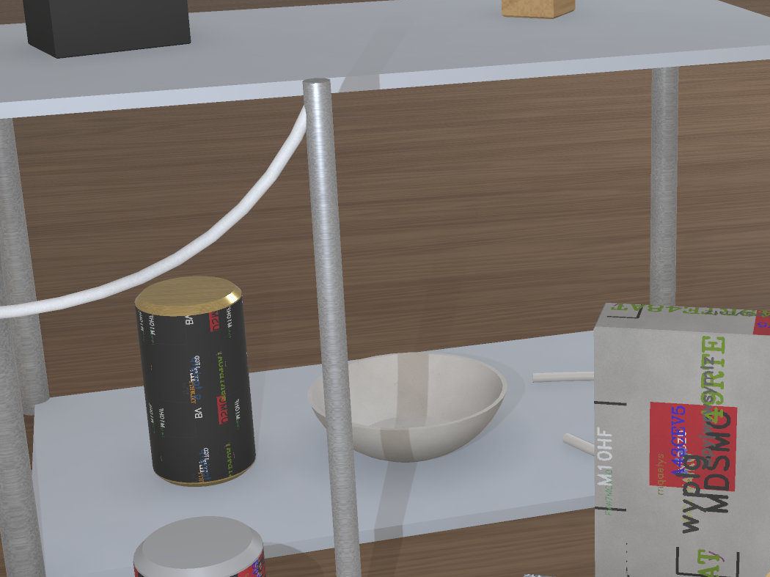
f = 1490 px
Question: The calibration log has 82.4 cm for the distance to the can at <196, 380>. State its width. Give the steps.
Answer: Distance = 82.4 cm (from the question)
Edges: (143, 387), (248, 375)
Size in the image = √((248 − 143)² + (387 − 375)²) = 106 px
Real size = distance × size in the image ÷ focal length = 82.4 × 106 ÷ 1490 = 5.9 cm
